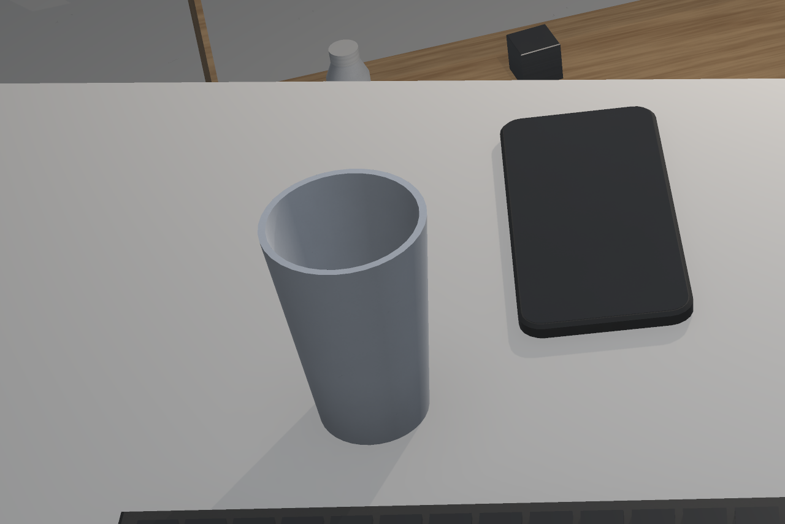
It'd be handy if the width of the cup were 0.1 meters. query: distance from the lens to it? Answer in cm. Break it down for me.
Actual size ≈ 5.7 cm
Endpoints: (282, 307), (427, 305)
Apparent size = √((427 - 282)² + (307 - 305)²) = 145 px
Focal length ≈ 2000 px
Distance from the camera = focal length · actual size / apparent size = 2000 · 5.7 / 145 = 78.6 cm
